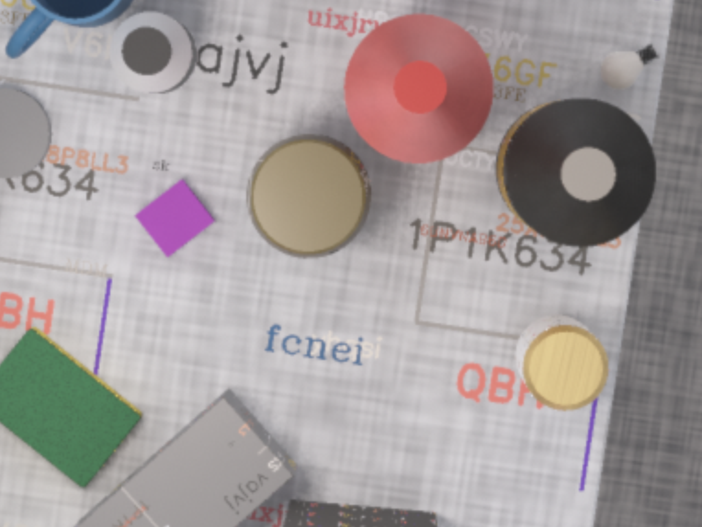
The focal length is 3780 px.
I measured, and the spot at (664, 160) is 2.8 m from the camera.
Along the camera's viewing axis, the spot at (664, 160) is 2.8 m out.
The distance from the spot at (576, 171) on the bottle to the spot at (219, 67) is 0.33 m.
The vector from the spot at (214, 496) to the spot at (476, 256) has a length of 0.2 m.
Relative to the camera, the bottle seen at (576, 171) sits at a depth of 1.84 m.
